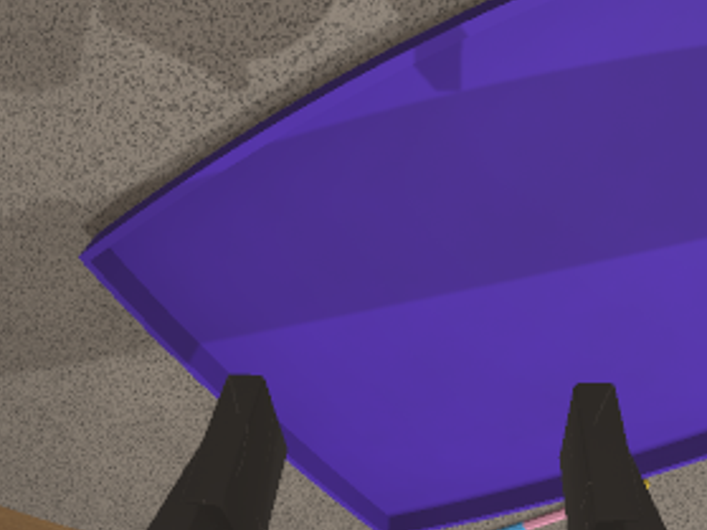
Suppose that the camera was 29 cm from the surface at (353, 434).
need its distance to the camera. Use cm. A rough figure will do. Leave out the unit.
29

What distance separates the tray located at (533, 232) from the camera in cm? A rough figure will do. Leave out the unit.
20

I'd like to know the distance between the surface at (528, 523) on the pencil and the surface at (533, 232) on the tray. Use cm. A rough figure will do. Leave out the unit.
21

